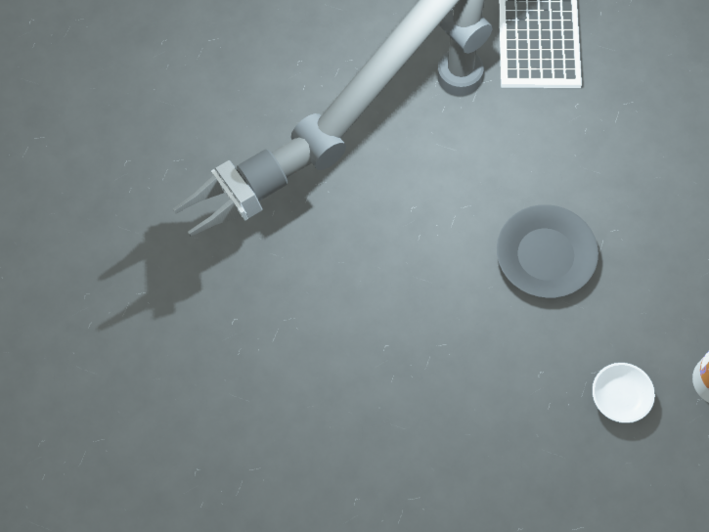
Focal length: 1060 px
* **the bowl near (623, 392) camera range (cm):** 154
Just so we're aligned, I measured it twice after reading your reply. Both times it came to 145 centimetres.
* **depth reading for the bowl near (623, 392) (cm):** 145
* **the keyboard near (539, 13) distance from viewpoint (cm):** 168
